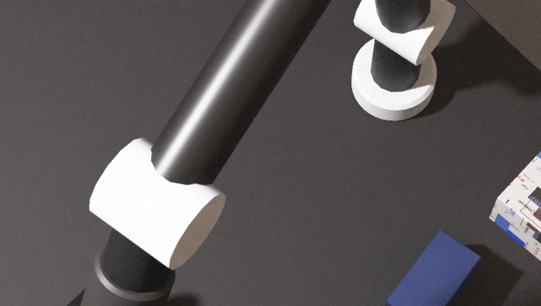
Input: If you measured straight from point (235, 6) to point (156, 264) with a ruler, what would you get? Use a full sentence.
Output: The 3D distance between point (235, 6) and point (156, 264) comes to 54.7 centimeters.
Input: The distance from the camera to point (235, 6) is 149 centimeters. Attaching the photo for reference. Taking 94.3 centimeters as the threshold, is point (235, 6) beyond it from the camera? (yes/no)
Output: Yes
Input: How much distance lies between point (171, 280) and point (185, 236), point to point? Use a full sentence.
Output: Taking depth into account, point (171, 280) and point (185, 236) are 8.7 centimeters apart.
